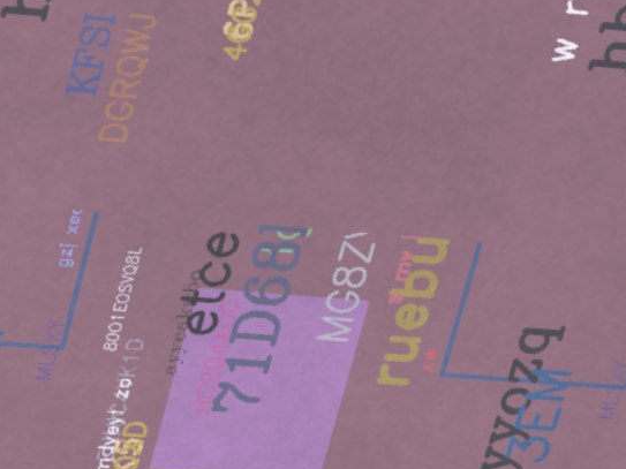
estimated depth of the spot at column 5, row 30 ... 57.5 cm
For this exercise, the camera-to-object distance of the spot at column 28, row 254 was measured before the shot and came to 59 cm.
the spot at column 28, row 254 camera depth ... 59 cm
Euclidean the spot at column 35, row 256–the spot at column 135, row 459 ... 2.8 cm
